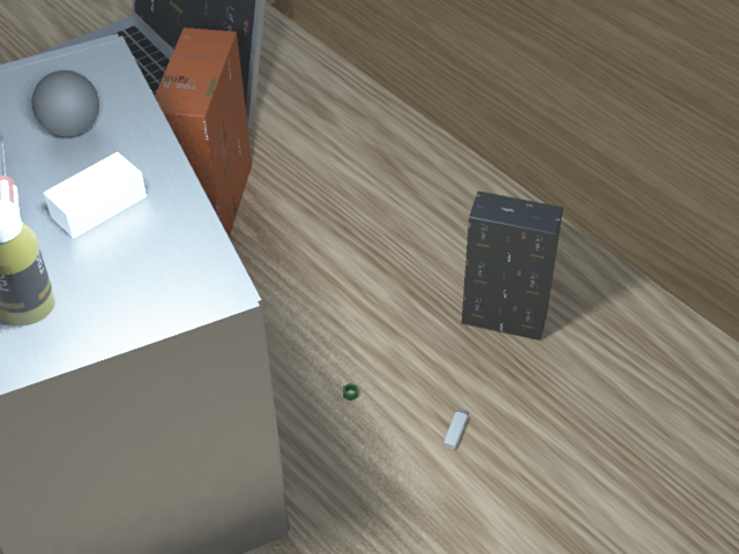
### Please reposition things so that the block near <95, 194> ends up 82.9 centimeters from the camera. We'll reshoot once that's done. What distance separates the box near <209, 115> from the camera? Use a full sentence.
The distance from the camera to the box near <209, 115> is 126.7 centimeters.

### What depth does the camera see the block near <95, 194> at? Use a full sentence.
Measured from the camera, the block near <95, 194> is 93.1 centimeters away.

